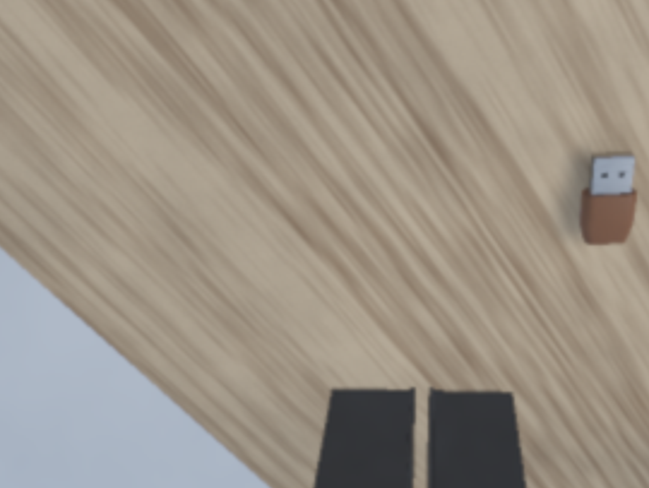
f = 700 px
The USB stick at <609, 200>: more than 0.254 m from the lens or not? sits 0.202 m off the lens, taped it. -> No
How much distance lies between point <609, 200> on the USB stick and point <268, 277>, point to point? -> 0.113 m
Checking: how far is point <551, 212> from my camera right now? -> 0.215 m
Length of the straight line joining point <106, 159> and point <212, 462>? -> 0.13 m
